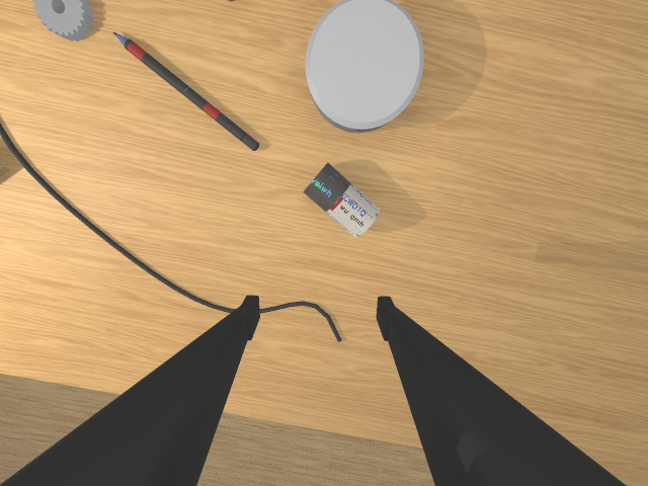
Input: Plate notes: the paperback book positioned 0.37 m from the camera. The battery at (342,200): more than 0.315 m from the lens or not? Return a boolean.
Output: false
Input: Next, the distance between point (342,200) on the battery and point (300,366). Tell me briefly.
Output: Roughly 0.199 m in a straight line.
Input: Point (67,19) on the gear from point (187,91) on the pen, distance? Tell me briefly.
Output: About 0.099 m, straight-line.
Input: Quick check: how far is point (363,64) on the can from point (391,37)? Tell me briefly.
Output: About 0.024 m.
